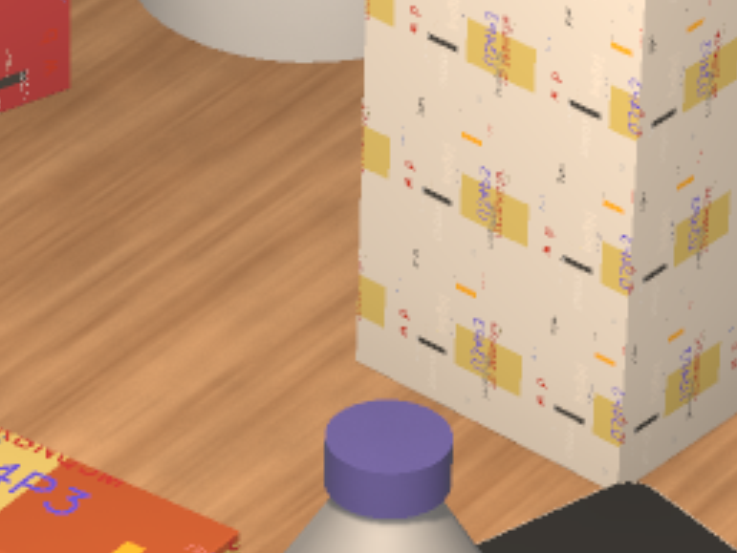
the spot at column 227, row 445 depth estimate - 6 feet
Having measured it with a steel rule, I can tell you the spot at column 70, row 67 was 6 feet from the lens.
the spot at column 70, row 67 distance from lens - 6 feet
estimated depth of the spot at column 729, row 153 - 5 feet
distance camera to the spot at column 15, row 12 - 6 feet
